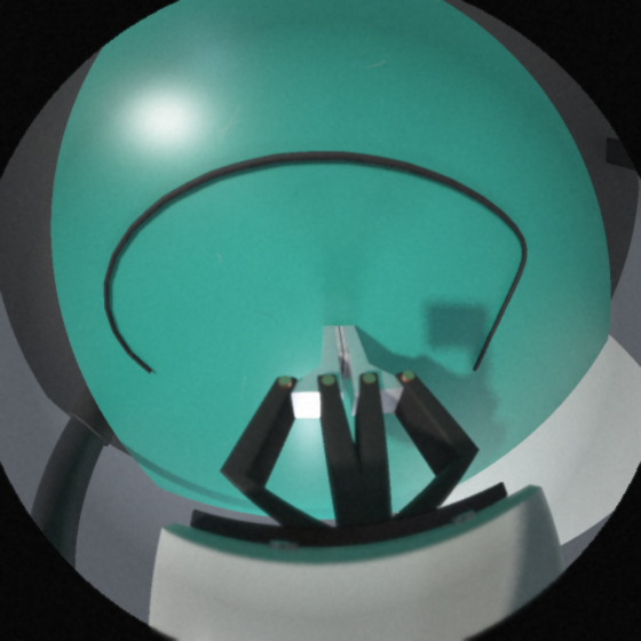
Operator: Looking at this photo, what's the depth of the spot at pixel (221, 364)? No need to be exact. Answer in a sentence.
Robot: The spot at pixel (221, 364) sits about 0.12 m away.
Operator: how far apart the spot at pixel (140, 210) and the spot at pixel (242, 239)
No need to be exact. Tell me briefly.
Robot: ~0.06 m
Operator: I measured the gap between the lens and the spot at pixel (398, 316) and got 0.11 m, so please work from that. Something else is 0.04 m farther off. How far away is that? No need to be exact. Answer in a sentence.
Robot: That comes to 0.15 m.
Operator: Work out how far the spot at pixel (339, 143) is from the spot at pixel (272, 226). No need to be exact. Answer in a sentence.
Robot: It comes to 0.04 m.
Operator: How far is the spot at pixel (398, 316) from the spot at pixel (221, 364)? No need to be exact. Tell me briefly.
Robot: 0.11 m
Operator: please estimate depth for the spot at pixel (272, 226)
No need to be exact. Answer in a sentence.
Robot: The depth is 0.08 m.
